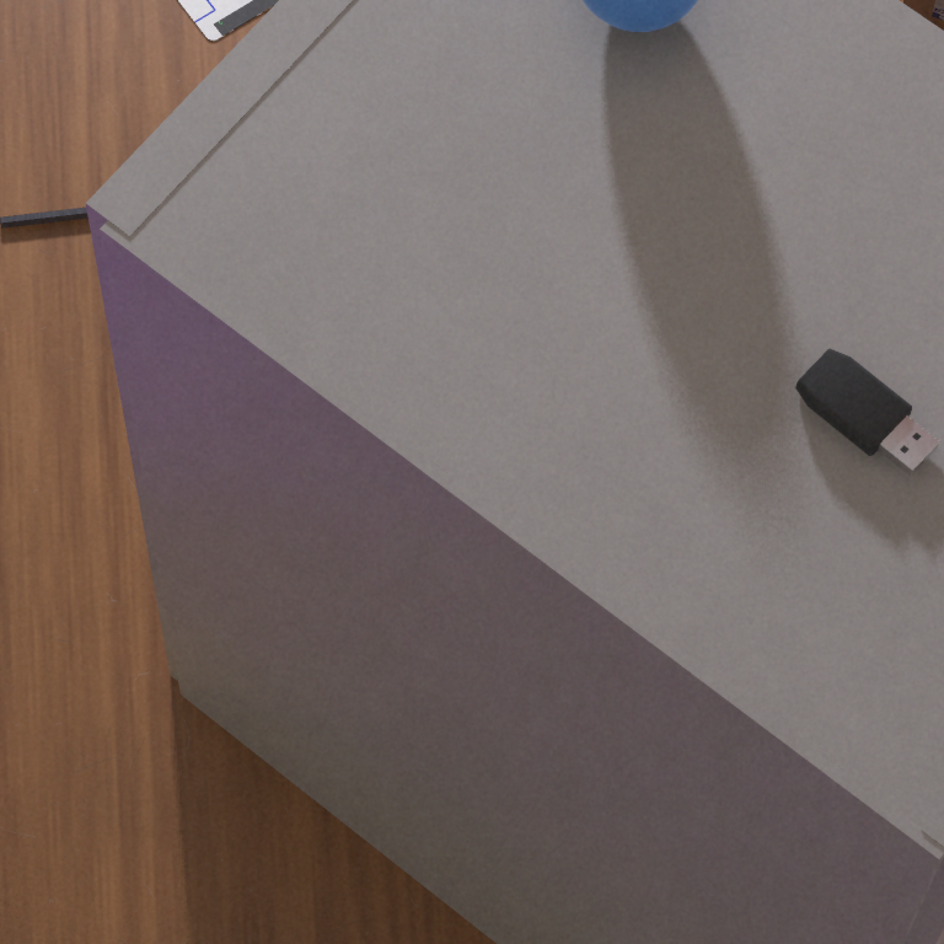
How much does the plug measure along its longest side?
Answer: About 4.1 cm.
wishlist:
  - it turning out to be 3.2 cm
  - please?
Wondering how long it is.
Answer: About 4.1 cm.
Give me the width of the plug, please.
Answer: About 1.9 cm.
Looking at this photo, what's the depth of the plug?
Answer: About 101.4 cm.
